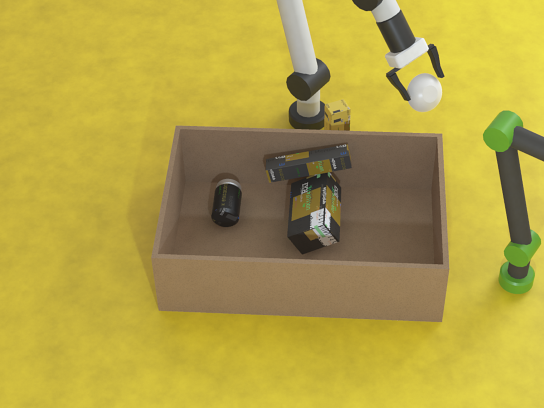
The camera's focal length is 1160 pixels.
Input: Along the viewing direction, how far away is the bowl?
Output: 2.54 metres
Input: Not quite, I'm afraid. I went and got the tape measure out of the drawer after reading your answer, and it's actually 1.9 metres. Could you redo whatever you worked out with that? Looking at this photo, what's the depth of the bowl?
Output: 1.9 metres
